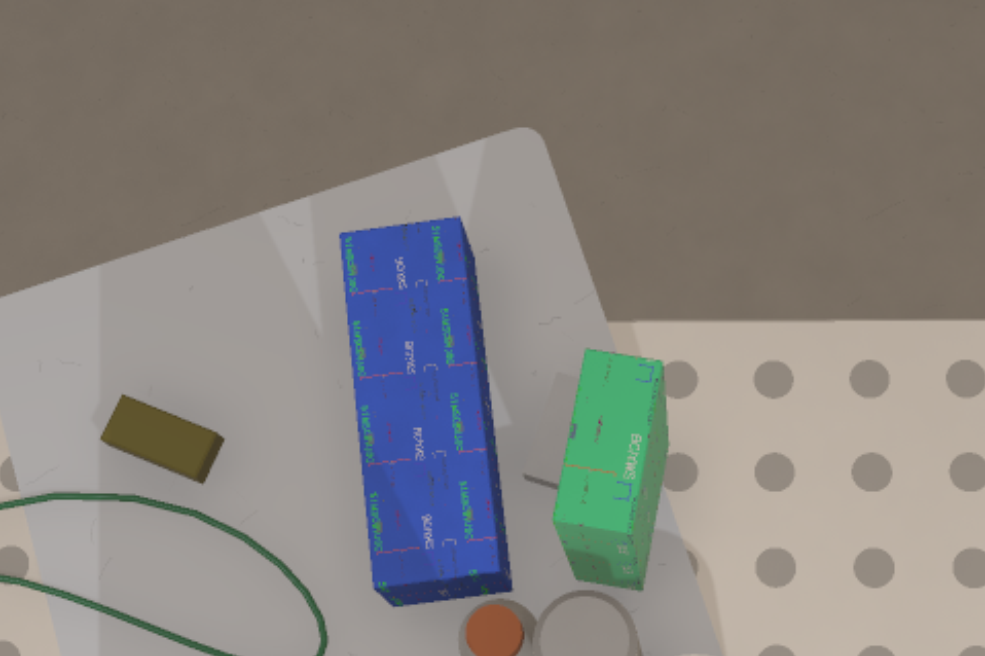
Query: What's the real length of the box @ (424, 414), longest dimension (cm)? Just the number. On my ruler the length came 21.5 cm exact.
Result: 21.5
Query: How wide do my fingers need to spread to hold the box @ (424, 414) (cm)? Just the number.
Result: 7.5
